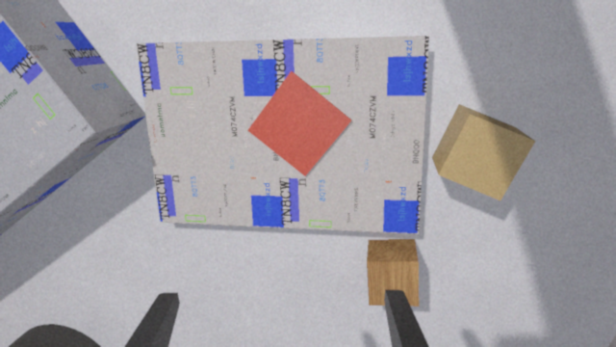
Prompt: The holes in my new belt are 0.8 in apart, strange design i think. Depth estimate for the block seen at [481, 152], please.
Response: approx. 10.2 in

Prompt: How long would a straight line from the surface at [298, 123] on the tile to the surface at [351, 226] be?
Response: approx. 3.2 in

